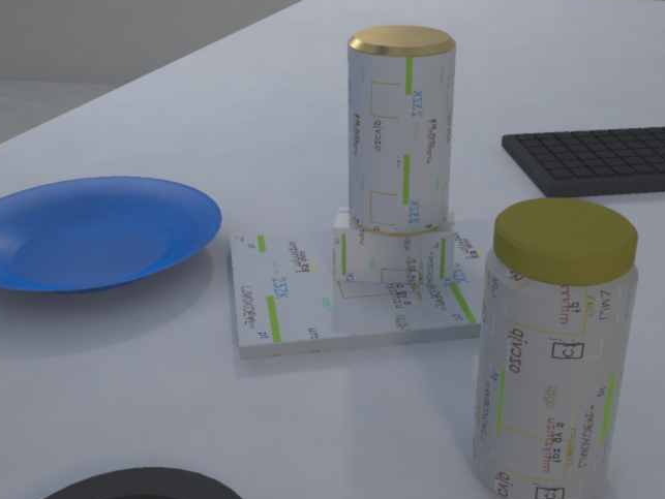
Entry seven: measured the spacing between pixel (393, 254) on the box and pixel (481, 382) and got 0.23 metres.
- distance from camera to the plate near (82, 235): 0.848 metres
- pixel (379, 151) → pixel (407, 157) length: 0.023 metres
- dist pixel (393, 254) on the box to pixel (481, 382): 0.23 metres
